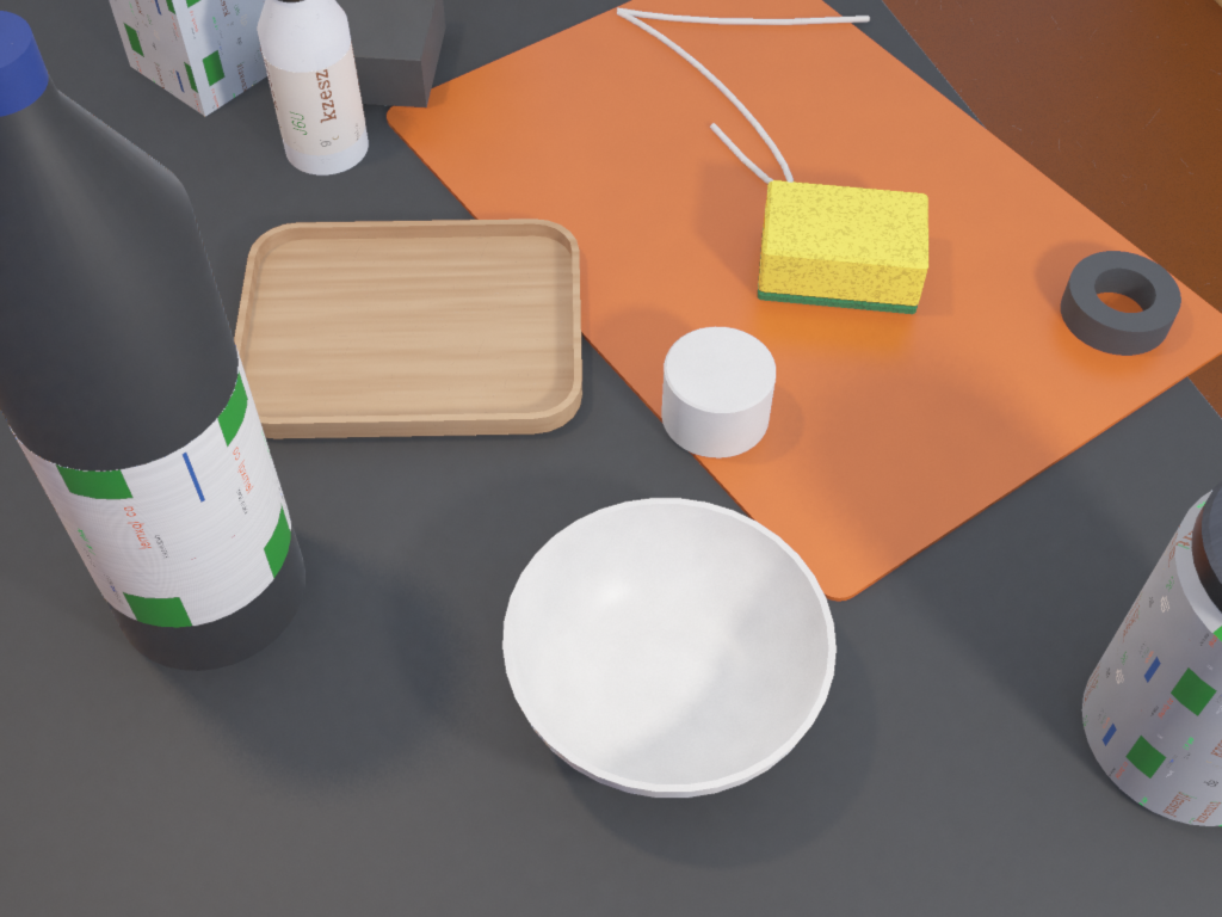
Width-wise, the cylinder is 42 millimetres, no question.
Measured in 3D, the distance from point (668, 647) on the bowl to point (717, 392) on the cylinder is 102 millimetres.
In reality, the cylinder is 42 millimetres wide.
